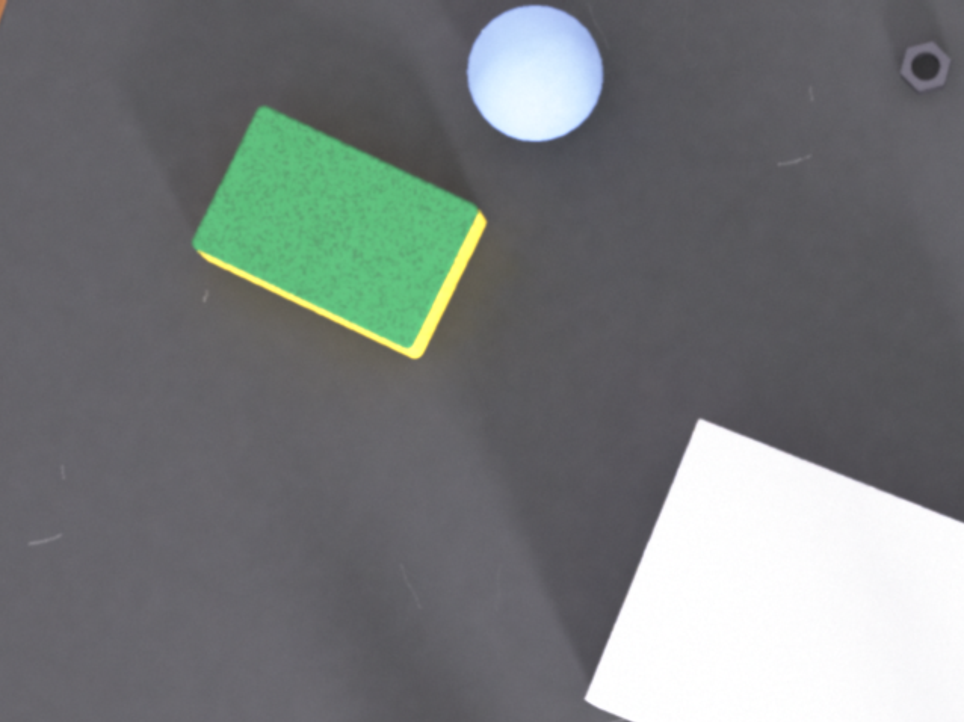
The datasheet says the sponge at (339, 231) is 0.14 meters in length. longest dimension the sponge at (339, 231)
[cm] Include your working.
Physical span = 14.0 cm (your figure)
No estimate is needed, so the answer is 14.0 cm.
